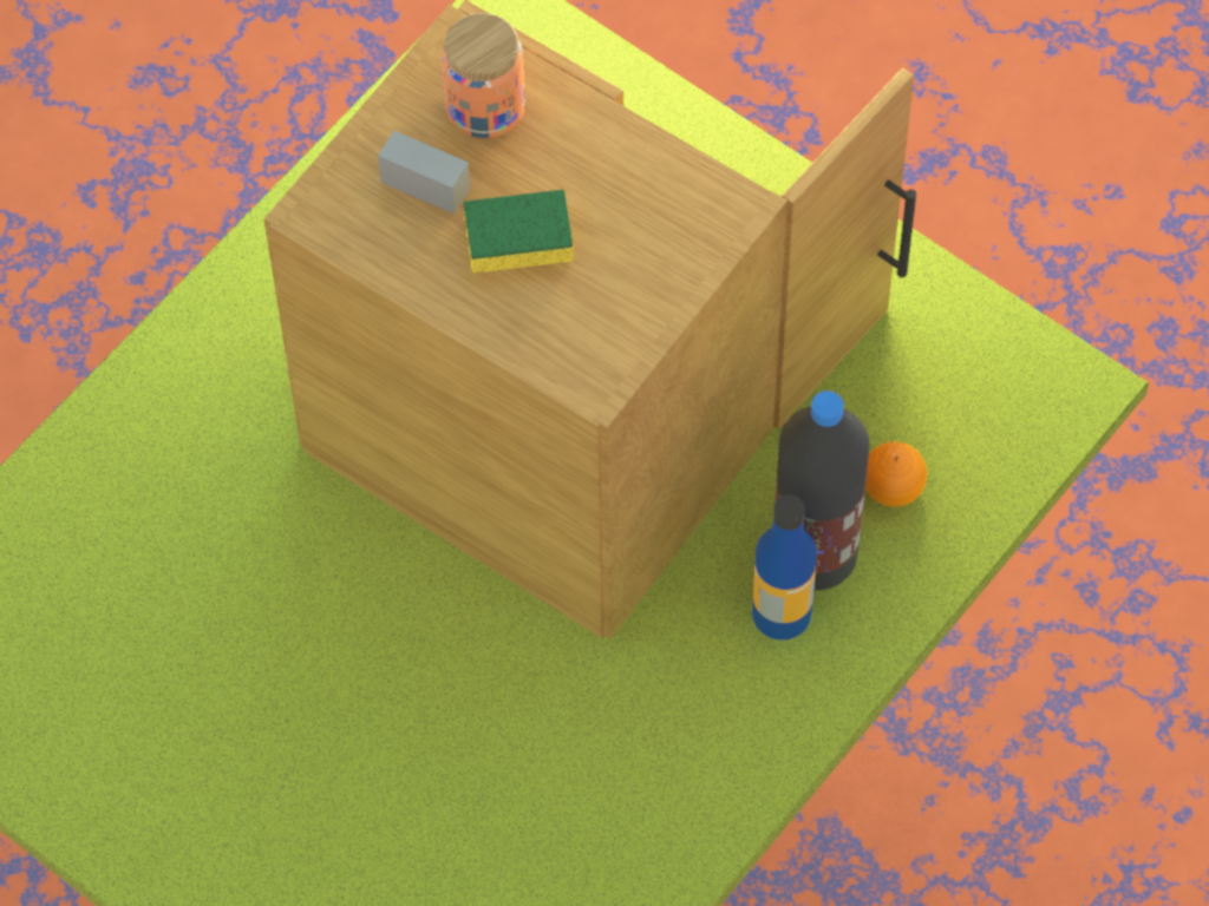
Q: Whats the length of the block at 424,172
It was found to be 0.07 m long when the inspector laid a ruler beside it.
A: 0.07 m
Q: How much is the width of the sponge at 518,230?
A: approximately 0.07 m
